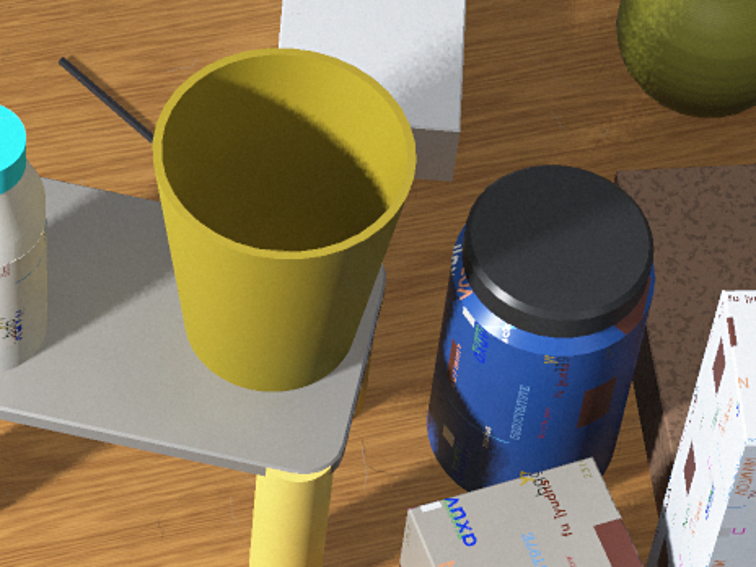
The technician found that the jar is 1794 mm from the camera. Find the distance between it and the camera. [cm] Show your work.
Depth = 179.4 cm (as stated)
Answer: 179.4 cm
